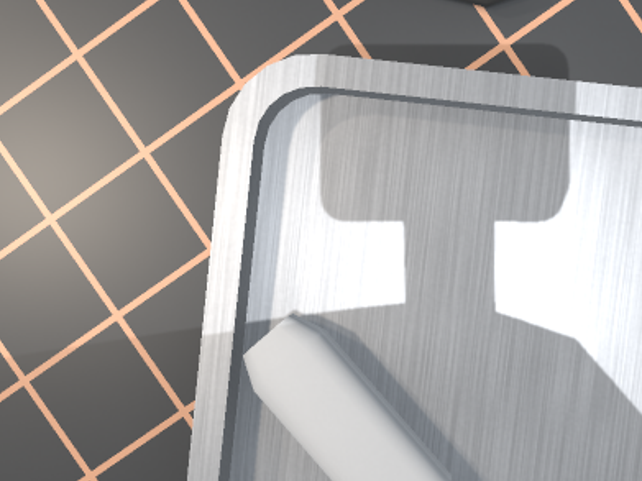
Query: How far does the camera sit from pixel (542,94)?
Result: 181 millimetres
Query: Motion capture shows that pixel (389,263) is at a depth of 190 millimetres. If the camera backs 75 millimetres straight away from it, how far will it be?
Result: 265 millimetres
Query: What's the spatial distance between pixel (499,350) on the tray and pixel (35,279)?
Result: 87 millimetres
